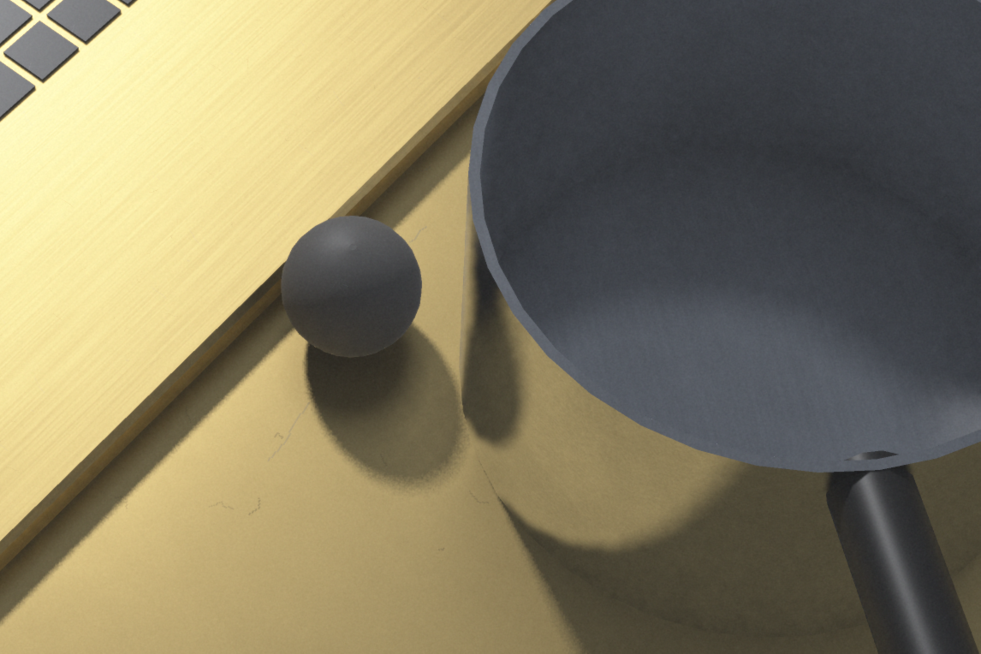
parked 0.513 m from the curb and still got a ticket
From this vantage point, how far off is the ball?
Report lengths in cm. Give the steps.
Physical size ≈ 3.9 cm
Edge pixels: (286, 314), (415, 259)
Size in pixels = √((415 - 286)² + (314 - 259)²) = 140 px
Focal length ≈ 2770 px
Depth = focal length × physical size / size in pixels = 2770 × 3.9 / 140 = 77.2 cm
